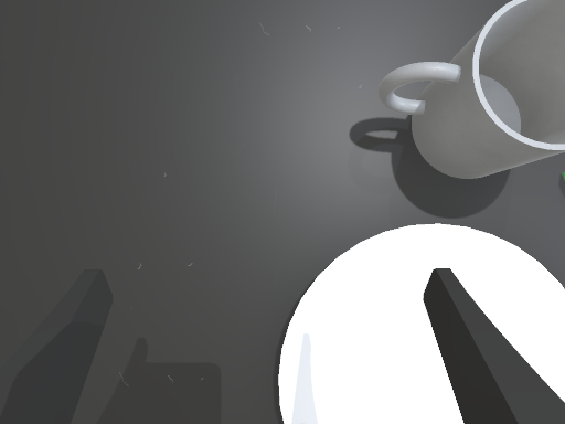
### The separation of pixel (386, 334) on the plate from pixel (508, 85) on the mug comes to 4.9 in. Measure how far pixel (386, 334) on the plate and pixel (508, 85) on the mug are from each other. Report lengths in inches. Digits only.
4.9

